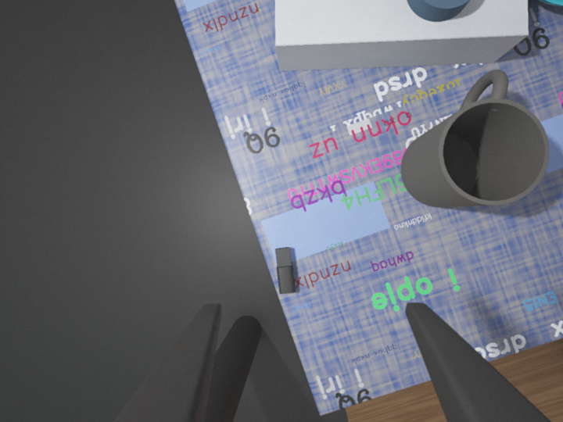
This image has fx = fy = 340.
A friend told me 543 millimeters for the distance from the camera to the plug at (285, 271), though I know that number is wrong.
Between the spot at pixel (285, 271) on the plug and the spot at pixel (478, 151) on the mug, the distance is 214 millimeters.
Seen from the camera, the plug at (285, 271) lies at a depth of 328 millimeters.
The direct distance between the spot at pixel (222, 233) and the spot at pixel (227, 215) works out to 56 millimeters.
